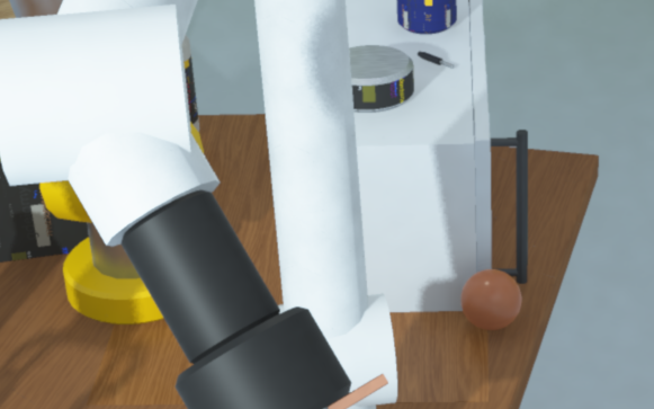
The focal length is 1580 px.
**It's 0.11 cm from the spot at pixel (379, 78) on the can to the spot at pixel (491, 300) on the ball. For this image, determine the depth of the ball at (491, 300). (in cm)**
143.4 cm, roughly.

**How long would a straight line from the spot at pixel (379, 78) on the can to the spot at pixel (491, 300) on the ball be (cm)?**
0.11 cm can't be right. It looks like about 23 cm.

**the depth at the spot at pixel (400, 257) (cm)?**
The spot at pixel (400, 257) sits about 147.5 cm away.

